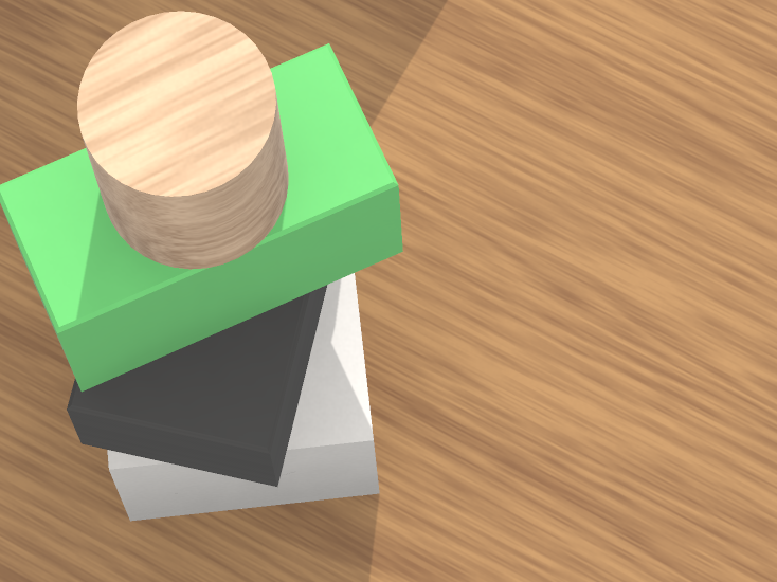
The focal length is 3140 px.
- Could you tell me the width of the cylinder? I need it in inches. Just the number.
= 1.2
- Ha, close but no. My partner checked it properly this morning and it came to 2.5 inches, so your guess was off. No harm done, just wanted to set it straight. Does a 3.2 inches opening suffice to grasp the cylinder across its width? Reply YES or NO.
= YES
